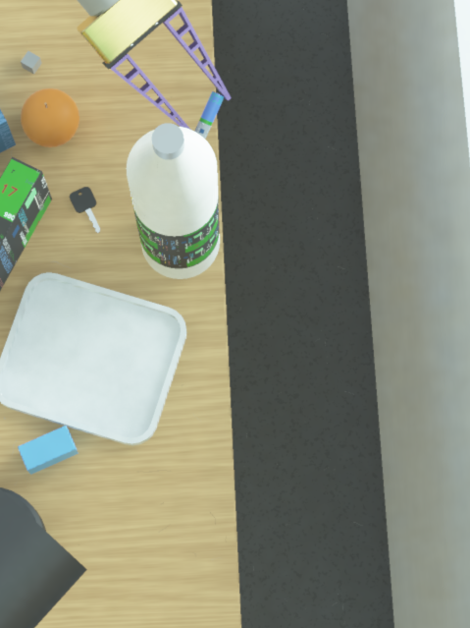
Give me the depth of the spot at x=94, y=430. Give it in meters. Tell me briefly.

The camera is separated from the spot at x=94, y=430 by 1.59 m.

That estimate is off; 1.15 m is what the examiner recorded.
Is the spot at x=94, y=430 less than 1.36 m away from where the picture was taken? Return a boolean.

True

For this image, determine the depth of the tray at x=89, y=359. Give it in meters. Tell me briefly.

The distance between the lens and the tray at x=89, y=359 is 1.17 m.

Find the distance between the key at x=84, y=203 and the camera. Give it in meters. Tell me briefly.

The range from the camera to the key at x=84, y=203 is 1.2 m.

